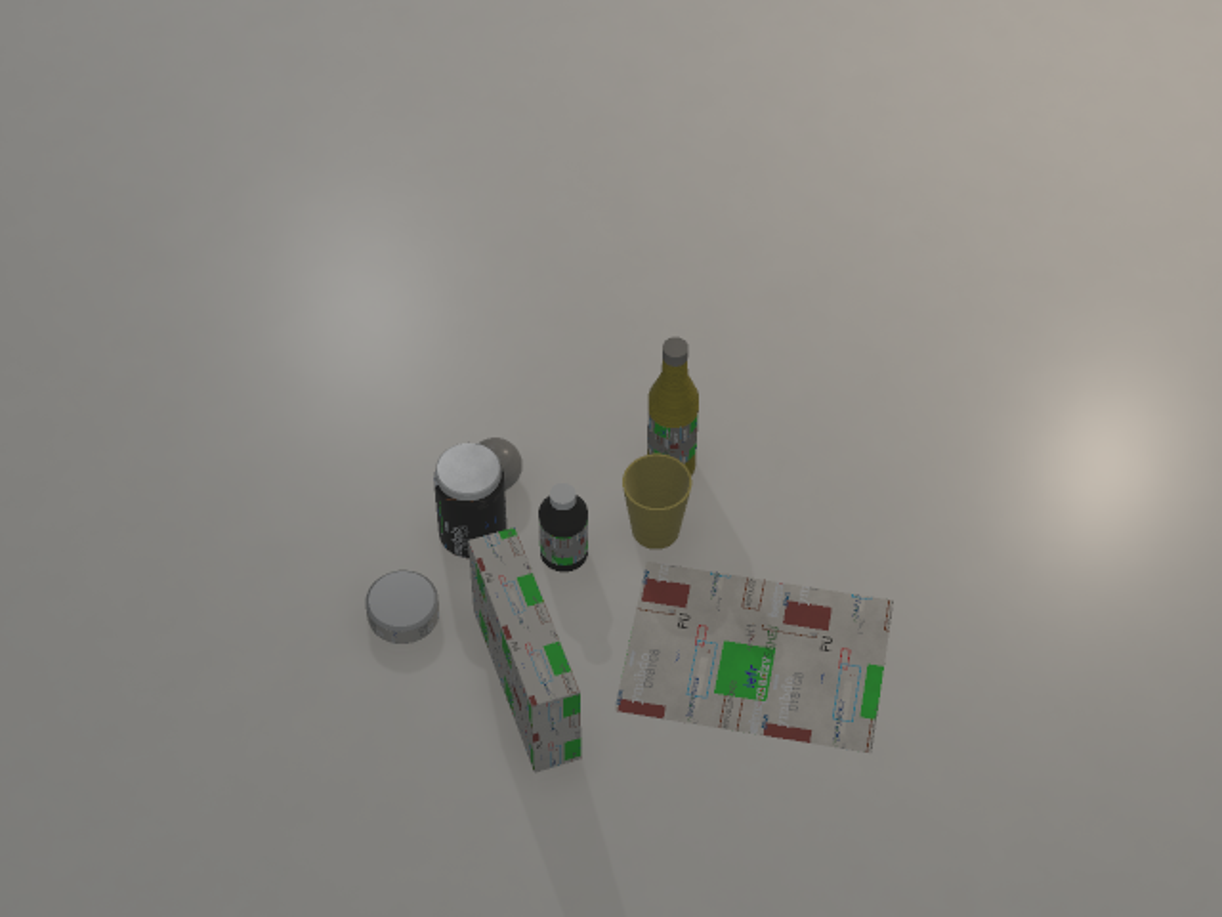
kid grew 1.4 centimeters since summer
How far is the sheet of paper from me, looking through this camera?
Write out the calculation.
Actual span: about 29.5 cm
Edges: (630, 636), (881, 676)
Apparent span = sqrt((881 - 630)^2 + (676 - 636)^2) = 254 px
Focal length: about 2500 px
Depth = focal length * actual span / apparent span = 2500 * 29.5 / 254 = 290.4 cm
